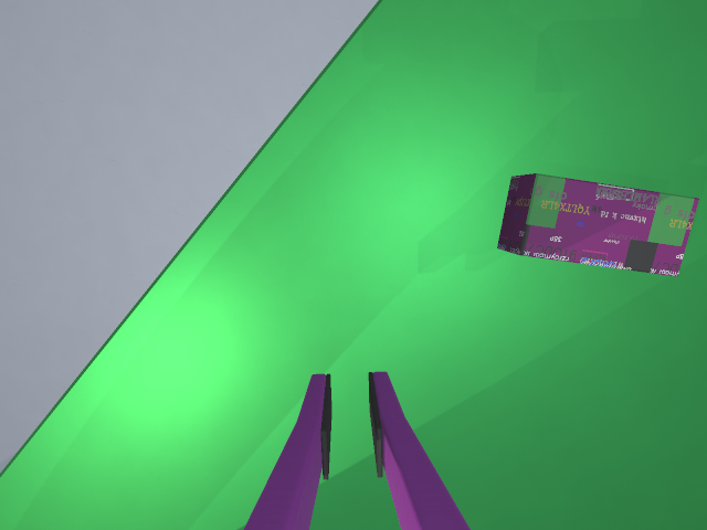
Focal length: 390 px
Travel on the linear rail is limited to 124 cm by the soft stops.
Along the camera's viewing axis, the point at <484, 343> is 23 cm out.
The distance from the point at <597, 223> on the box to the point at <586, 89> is 7 cm.
